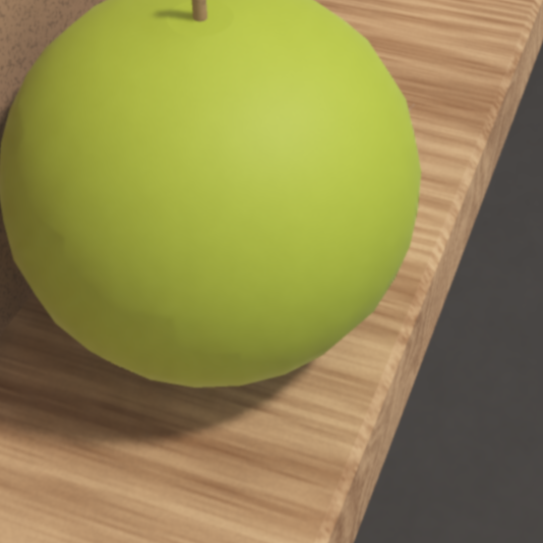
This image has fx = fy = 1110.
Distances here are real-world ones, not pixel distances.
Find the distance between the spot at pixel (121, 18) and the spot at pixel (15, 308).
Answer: about 77 mm
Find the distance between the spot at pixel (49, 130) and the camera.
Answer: about 186 mm
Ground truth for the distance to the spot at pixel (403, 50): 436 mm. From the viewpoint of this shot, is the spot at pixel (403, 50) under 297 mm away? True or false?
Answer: false
